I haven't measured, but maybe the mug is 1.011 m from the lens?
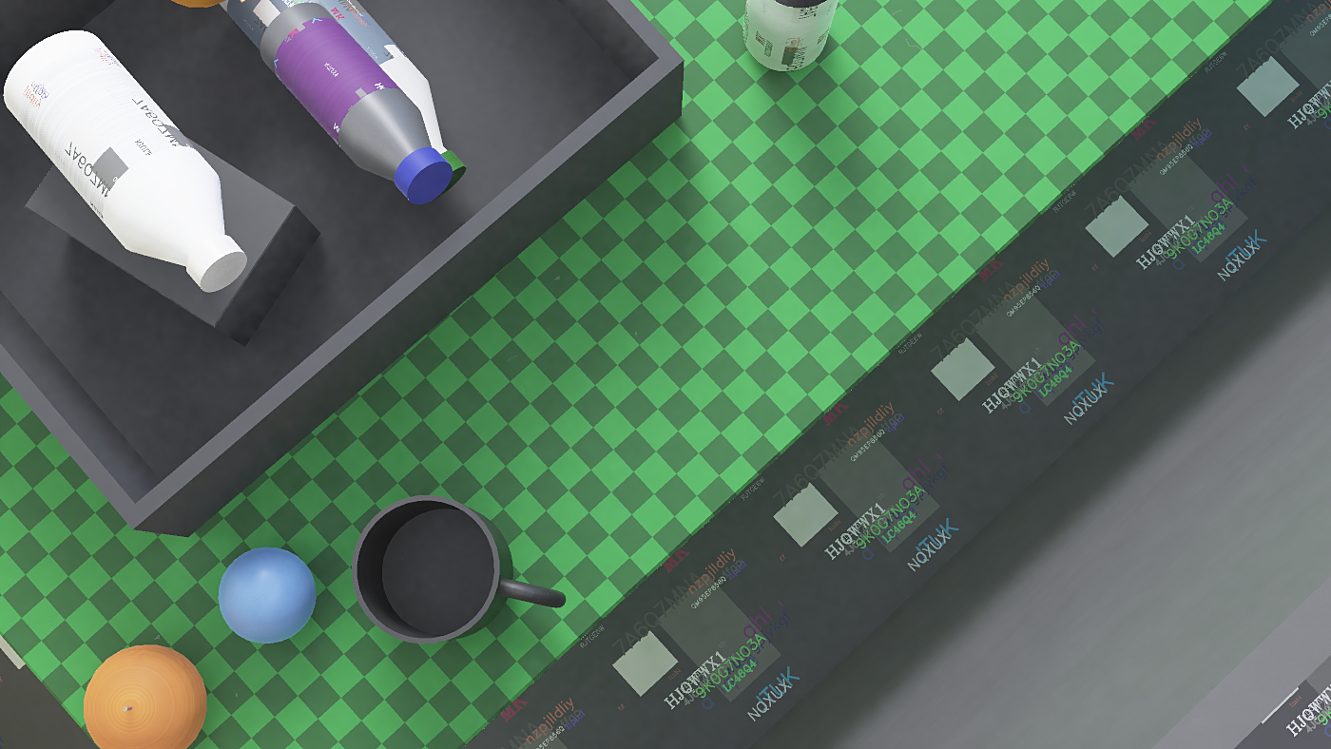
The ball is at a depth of 1.064 m.
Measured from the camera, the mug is 1.118 m away.
